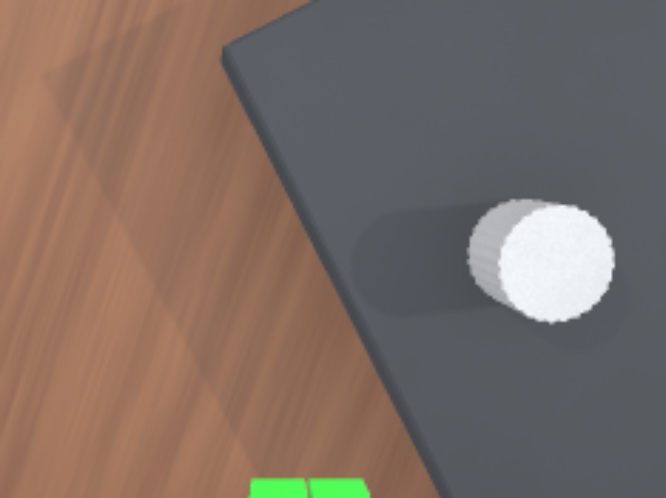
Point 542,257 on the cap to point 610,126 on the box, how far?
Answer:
Approx. 3.5 centimeters
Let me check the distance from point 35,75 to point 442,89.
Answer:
Approx. 9 centimeters
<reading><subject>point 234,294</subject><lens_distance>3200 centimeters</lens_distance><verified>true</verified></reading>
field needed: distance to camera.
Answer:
I think there's been a mix-up: it looks like 14.8 centimeters, not 3200 centimeters.
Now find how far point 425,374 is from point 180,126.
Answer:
Approx. 7.7 centimeters
